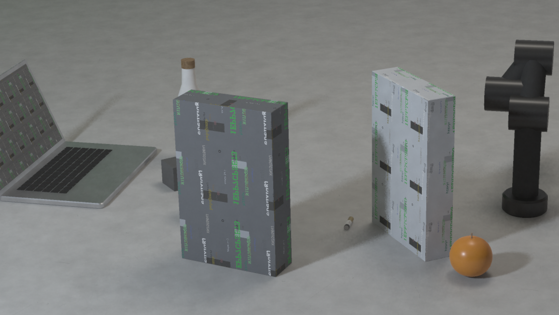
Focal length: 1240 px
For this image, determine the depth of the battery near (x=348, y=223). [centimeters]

239 cm

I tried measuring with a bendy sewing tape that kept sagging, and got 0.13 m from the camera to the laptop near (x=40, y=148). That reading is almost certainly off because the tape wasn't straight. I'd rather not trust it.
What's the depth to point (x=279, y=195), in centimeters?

217 cm

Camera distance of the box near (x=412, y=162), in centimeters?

222 cm

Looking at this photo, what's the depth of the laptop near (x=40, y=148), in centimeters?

276 cm

